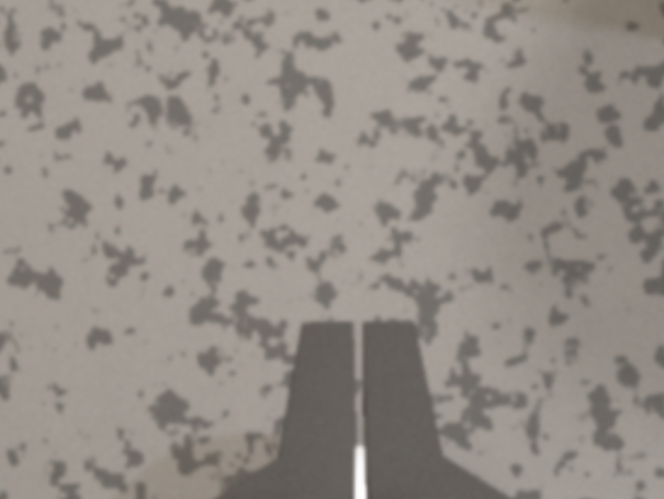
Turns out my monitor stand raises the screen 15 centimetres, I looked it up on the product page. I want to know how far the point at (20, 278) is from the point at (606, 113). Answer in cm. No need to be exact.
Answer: roughly 14 centimetres
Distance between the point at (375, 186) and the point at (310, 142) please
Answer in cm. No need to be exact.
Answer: The distance is about 2 centimetres.
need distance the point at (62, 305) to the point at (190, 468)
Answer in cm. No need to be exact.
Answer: 5 centimetres
